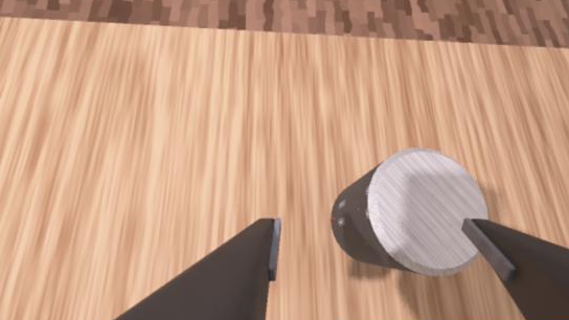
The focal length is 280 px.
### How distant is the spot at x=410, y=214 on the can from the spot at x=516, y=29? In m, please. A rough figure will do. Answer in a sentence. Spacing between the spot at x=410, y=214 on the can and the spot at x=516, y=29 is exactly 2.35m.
It comes to 2.35m.

